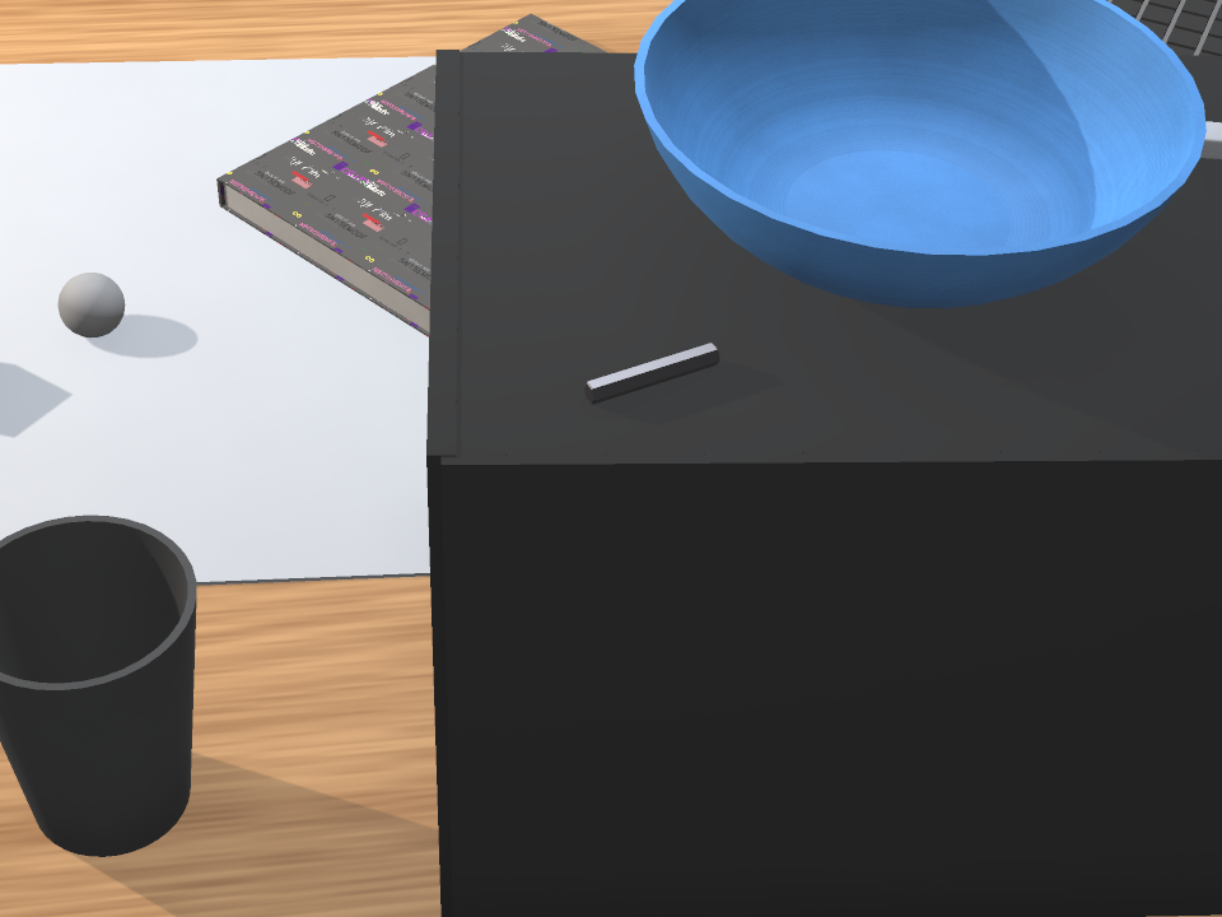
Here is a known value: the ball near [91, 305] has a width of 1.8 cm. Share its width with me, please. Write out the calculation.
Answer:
Real size ≈ 1.8 cm (given)
Answer: 1.8 cm
